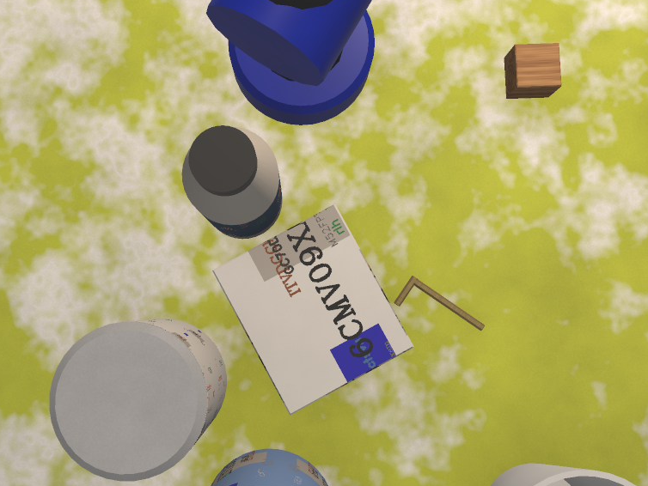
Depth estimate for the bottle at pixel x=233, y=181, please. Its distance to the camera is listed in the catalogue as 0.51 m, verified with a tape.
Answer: 0.51 m
